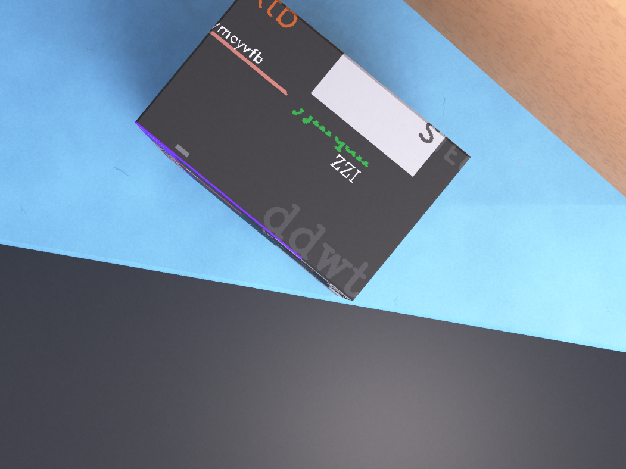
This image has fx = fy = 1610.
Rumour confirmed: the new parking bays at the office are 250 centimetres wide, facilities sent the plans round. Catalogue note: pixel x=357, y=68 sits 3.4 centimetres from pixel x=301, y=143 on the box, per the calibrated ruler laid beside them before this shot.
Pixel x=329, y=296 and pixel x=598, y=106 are 17.4 centimetres apart.
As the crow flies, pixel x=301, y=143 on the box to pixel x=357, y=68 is 3.4 centimetres.
